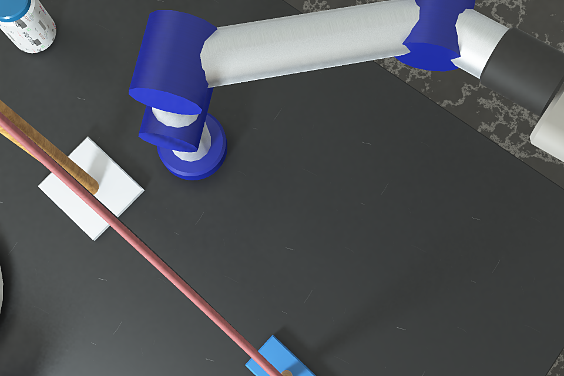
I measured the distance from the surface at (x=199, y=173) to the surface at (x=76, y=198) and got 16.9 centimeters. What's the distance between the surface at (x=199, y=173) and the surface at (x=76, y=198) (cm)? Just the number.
16.9
